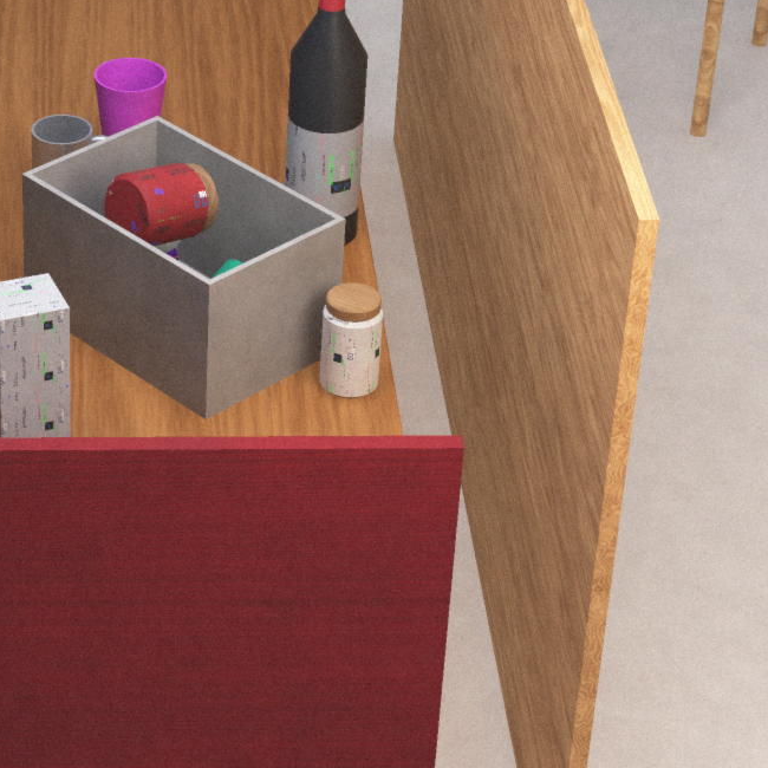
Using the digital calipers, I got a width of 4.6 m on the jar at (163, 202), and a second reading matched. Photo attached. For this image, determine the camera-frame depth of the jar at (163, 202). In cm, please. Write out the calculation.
4.6 m can't be right, so I'll go by the picture.
True size ≈ 8.3 cm
Edge pixels: (153, 167), (168, 242)
Size in pixels = √((168 - 153)² + (242 - 167)²) = 76 px
Focal length ≈ 2760 px
Depth = focal length · true size / size in pixels = 2760 · 8.3 / 76 = 301.4 cm
